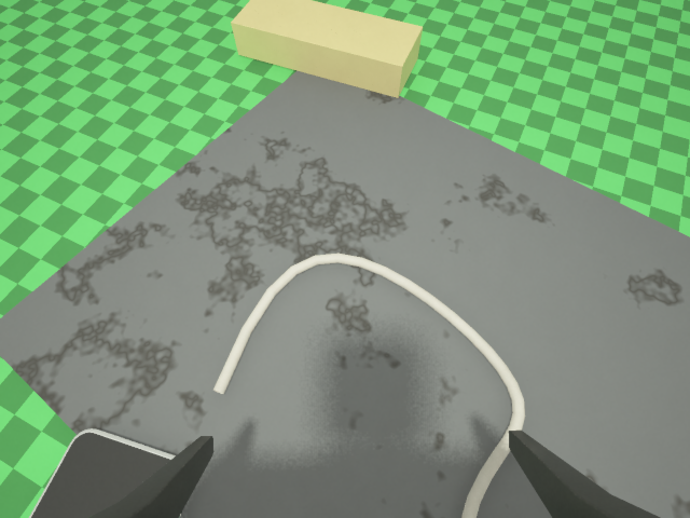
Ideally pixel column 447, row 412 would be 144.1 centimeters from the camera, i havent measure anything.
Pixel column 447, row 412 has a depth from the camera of 23.3 centimeters.
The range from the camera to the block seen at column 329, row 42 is 34 centimeters.
